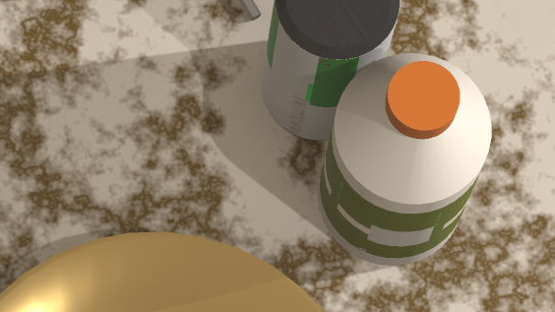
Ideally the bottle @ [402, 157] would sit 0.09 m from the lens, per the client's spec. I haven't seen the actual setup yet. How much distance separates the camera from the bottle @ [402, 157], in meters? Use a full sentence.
Seen from the camera, the bottle @ [402, 157] lies at a depth of 1.3 m.
